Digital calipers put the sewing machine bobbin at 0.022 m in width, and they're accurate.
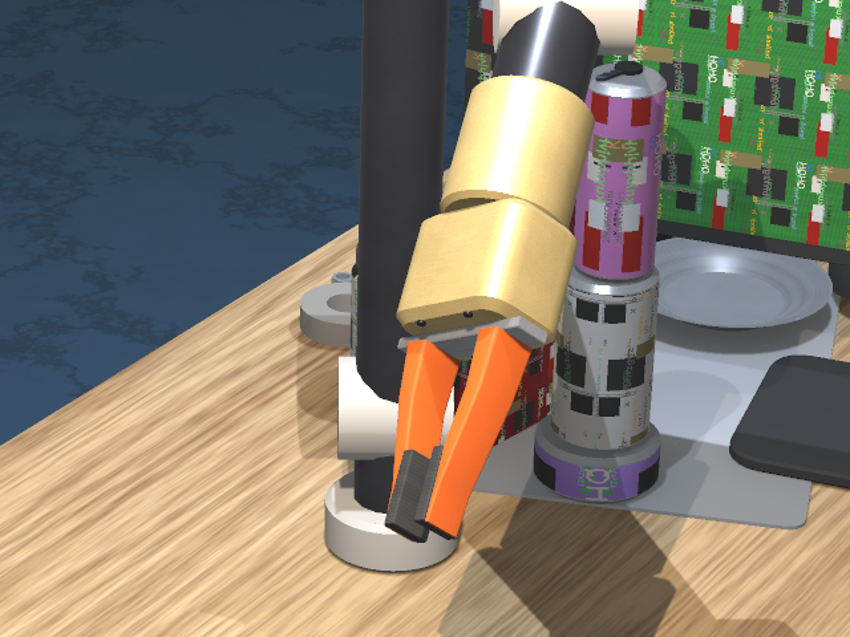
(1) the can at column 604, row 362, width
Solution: 0.06 m.
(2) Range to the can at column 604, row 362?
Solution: 1.82 m.
